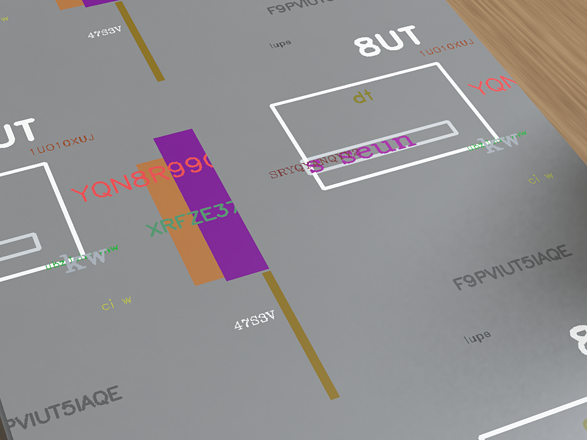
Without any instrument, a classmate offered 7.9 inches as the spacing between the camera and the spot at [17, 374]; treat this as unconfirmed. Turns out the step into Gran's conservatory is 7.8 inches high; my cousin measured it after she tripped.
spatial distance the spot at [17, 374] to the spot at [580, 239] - 5.1 inches
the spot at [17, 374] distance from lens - 9.5 inches
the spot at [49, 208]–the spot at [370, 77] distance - 3.6 inches
